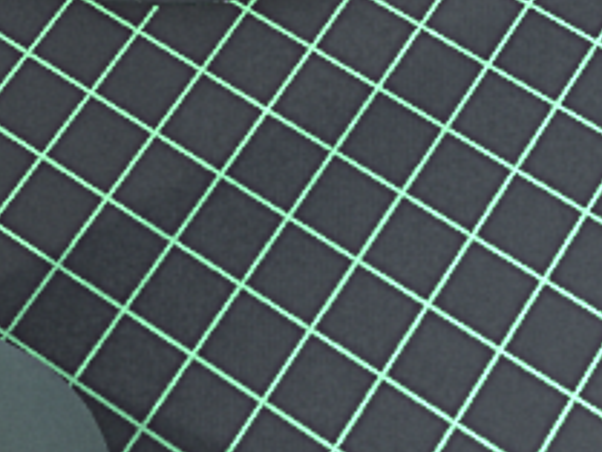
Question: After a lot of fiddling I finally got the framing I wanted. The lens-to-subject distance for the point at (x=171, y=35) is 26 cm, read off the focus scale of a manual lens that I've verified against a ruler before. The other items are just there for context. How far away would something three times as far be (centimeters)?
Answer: 78 cm.

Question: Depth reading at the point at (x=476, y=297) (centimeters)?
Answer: 23.8 cm.

